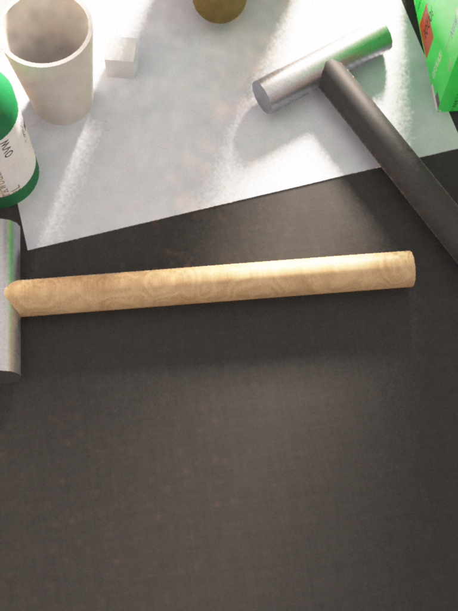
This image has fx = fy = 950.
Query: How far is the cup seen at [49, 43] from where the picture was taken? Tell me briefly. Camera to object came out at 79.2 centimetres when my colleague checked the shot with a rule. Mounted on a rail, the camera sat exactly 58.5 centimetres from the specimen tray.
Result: Seen from the camera, the cup seen at [49, 43] lies at a depth of 79.2 centimetres.
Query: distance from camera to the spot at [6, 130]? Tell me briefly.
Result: Relative to the camera, the spot at [6, 130] sits at a depth of 69.9 centimetres.
